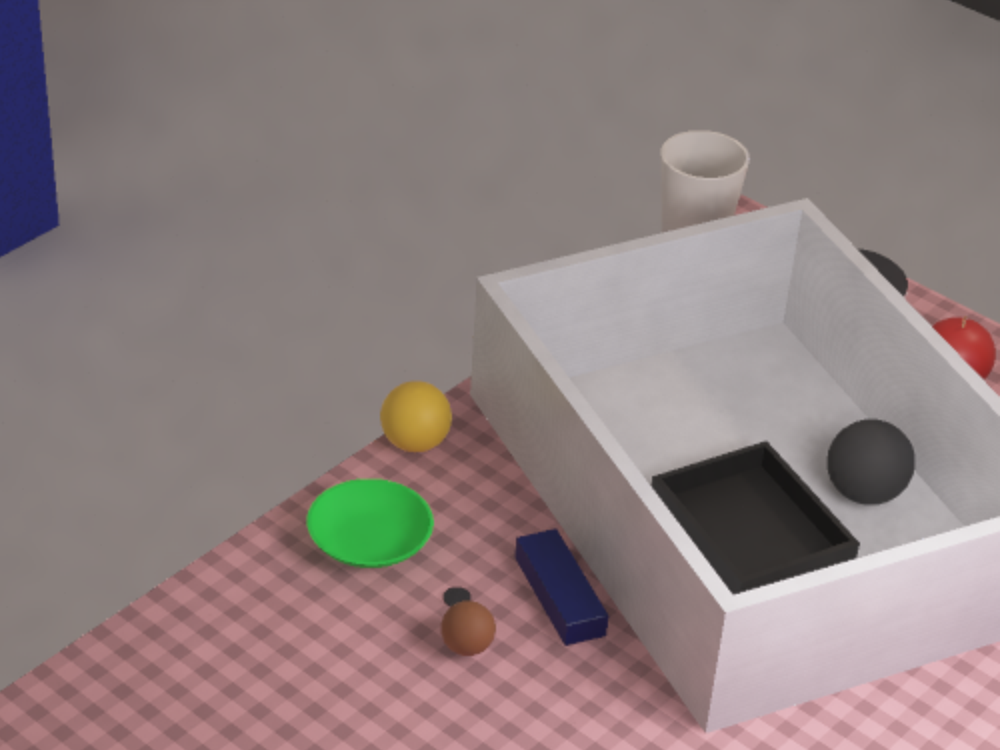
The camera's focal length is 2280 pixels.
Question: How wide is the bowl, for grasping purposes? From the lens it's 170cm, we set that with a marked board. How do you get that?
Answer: Depth = 170.0 cm (given)
Edges: (309, 523), (433, 523)
Apparent span = 433 - 309 = 124 px
Real span = depth × apparent span / focal length = 170.0 × 124 / 2280 = 9.2 cm
